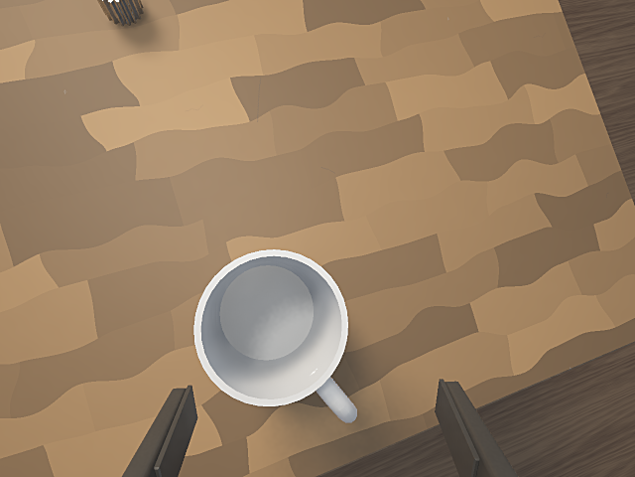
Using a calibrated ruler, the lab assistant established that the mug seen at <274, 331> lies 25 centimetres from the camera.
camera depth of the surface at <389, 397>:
26 centimetres
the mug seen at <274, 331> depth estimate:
25 centimetres
